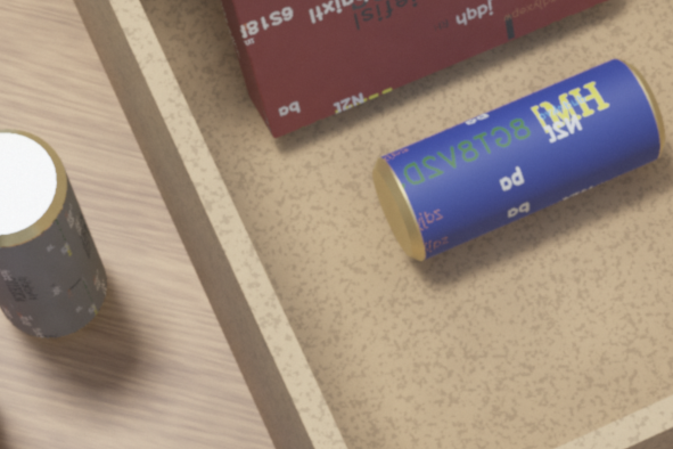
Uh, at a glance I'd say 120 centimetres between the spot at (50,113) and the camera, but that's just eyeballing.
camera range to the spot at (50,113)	92 centimetres.
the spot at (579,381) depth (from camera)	86.2 centimetres.
